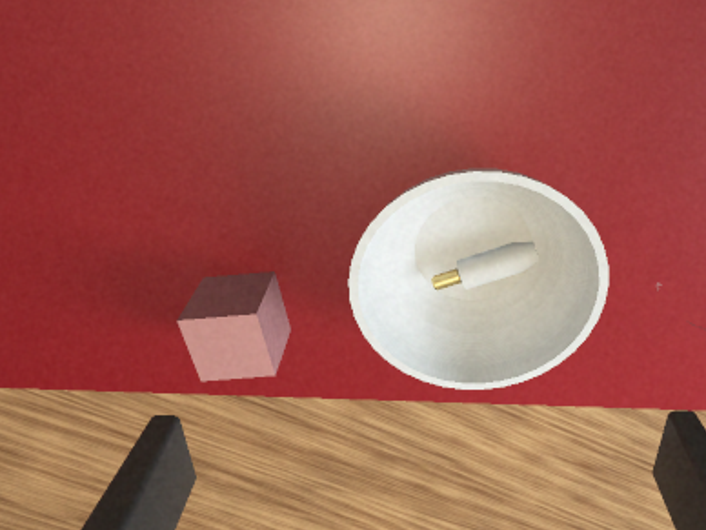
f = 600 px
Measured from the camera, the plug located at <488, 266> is 20.5 centimeters away.
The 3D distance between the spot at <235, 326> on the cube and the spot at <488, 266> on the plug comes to 9 centimeters.
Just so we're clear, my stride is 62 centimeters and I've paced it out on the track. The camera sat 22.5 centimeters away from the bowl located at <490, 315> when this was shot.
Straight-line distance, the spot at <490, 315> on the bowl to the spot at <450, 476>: 10.4 centimeters.
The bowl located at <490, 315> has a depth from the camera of 22.5 centimeters.
